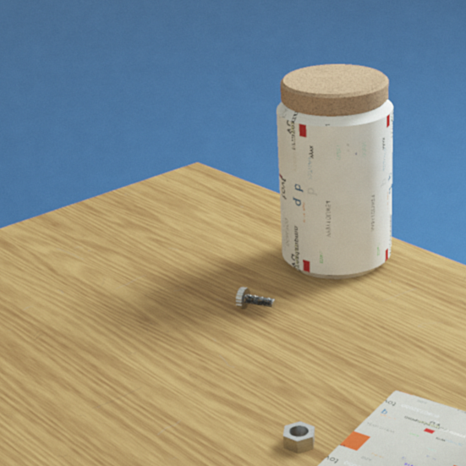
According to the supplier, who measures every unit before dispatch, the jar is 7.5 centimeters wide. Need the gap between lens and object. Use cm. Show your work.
Actual span = 7.5 cm, as given
Edges: (279, 171), (391, 171)
Span in the image = 391 - 279 = 112 px
Focal length: about 1090 px
Depth = focal length * actual span / span in the image = 1090 * 7.5 / 112 = 73.0 cm
